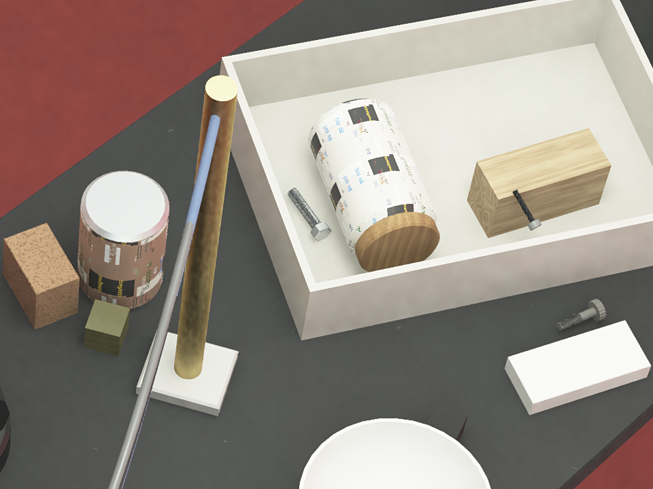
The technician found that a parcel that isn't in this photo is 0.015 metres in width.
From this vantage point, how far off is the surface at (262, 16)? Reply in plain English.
About 3.71 metres.
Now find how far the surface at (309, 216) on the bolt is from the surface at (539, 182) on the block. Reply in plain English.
Just about 0.21 metres.
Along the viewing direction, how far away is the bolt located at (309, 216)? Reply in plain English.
Depth: 2.38 metres.
